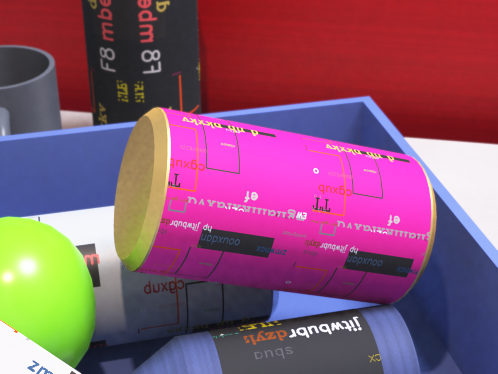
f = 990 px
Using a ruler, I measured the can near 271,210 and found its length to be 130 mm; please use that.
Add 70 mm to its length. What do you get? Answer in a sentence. That would be 200 mm.
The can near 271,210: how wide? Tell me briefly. 63 mm wide.
